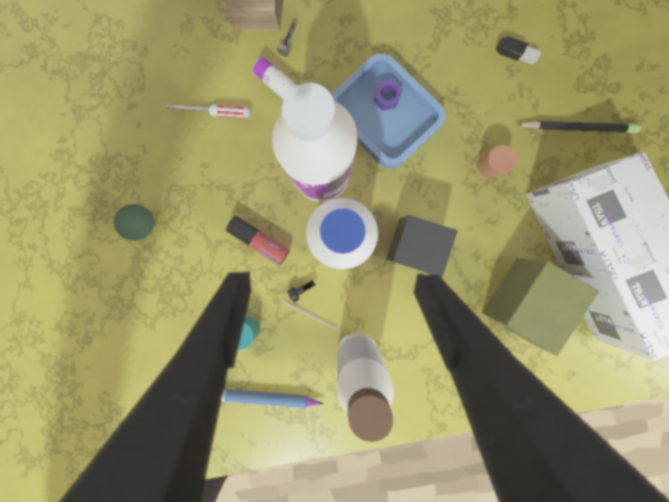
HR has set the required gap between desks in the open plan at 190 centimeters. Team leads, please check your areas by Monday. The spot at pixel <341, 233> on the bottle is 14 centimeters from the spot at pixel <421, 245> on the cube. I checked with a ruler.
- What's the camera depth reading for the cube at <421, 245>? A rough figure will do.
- Depth: 36 centimeters.
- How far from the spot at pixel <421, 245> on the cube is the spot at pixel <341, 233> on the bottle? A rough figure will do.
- It comes to 14 centimeters.
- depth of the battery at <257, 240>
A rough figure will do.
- That's 39 centimeters.
